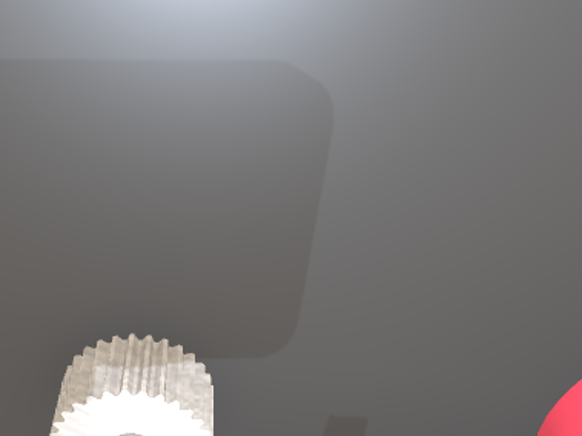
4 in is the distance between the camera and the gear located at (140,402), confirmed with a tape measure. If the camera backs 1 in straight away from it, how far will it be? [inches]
5 in
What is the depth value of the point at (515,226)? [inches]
about 4 in
